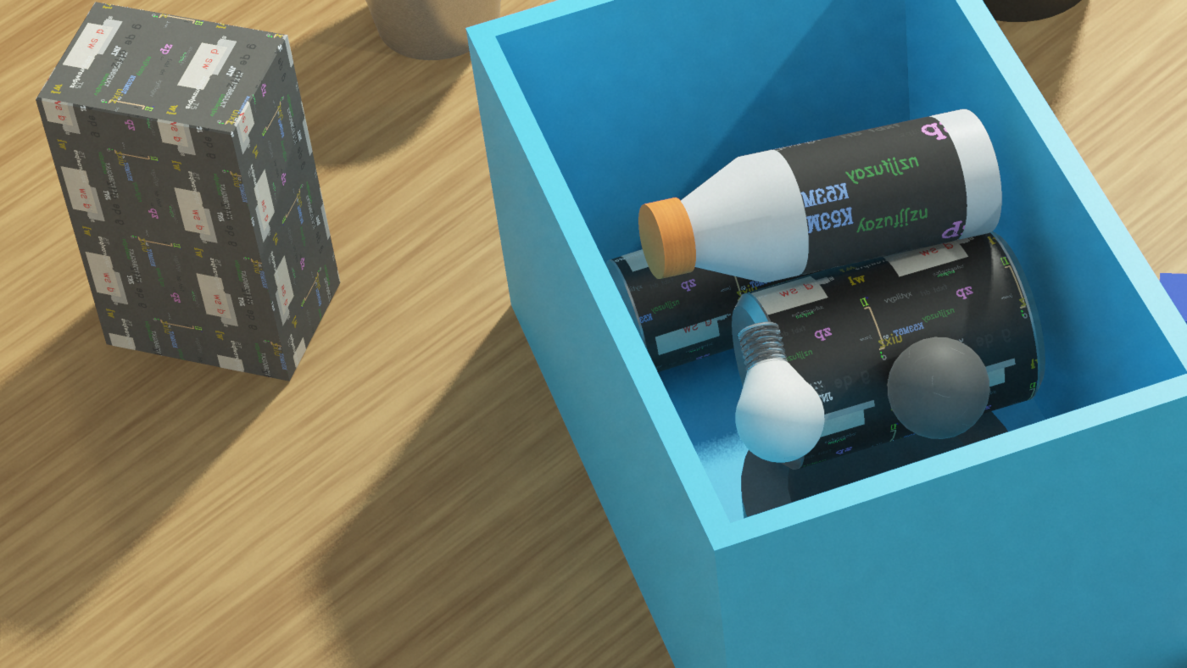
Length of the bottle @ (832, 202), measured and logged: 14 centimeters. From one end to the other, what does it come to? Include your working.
Physical size ≈ 14.0 cm (as stated)
No estimate is needed, so the answer is 14.0 cm.
